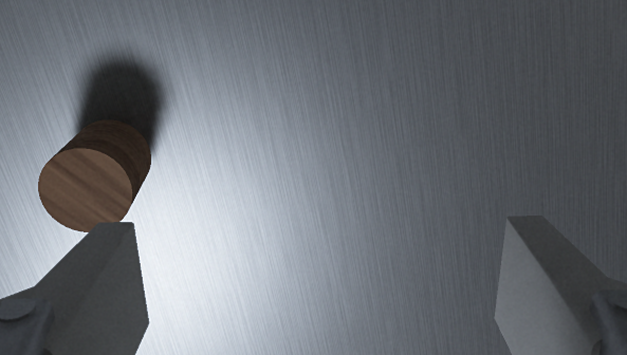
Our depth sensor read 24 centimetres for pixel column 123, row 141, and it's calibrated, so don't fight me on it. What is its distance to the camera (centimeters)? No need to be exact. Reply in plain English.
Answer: 24 centimetres.
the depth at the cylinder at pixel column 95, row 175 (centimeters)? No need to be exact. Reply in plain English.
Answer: It's 22 centimetres away.
